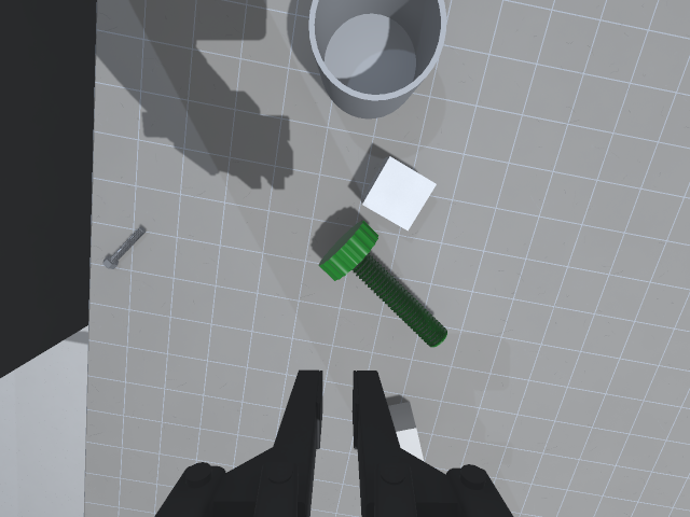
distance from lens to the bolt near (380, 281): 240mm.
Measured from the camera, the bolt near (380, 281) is 240mm away.
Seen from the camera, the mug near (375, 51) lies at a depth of 230mm.
